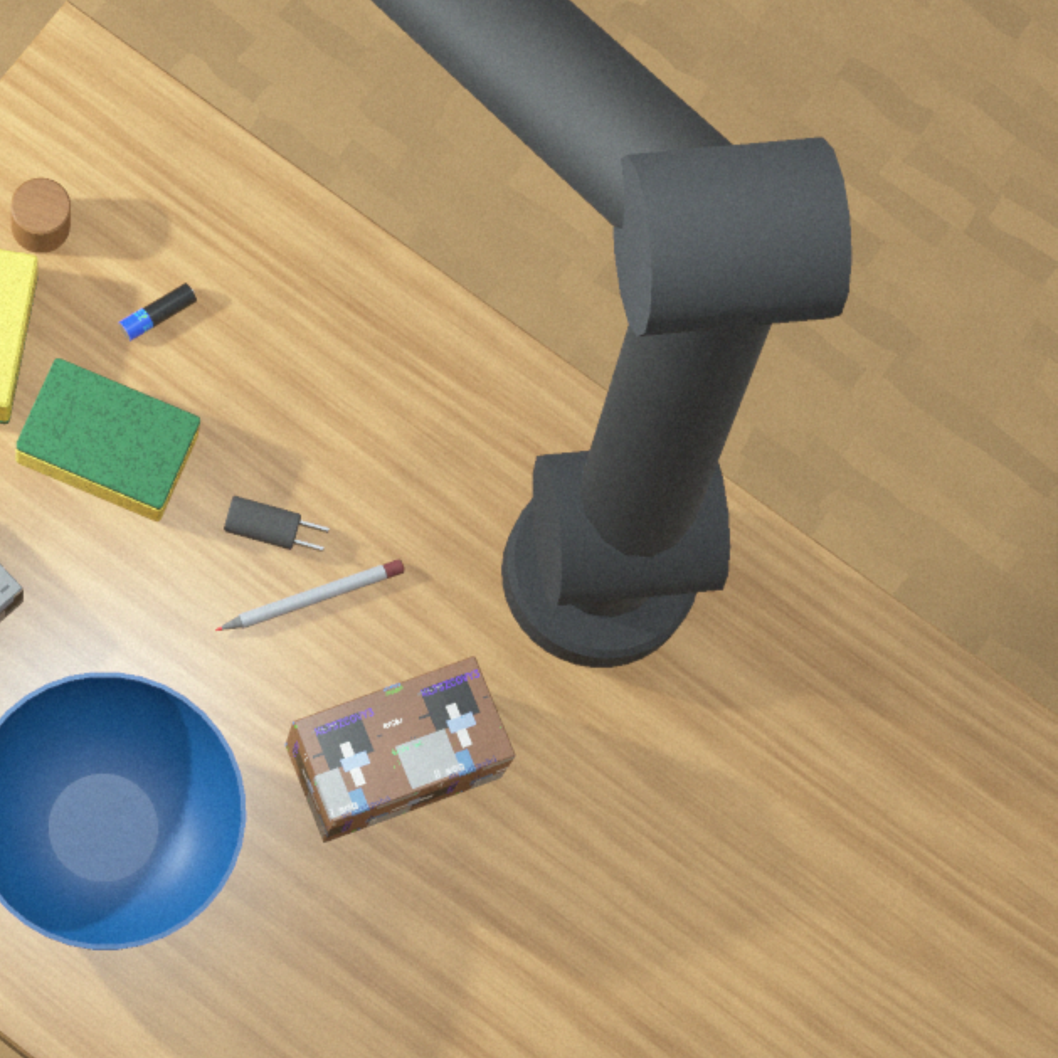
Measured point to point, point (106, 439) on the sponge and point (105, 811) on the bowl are 0.23 m apart.
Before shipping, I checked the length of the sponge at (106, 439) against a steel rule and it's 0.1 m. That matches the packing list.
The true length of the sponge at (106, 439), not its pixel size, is 0.1 m.
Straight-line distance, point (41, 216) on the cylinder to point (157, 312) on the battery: 0.09 m.
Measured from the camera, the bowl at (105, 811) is 2.14 m away.
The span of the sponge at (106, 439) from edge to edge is 0.07 m.
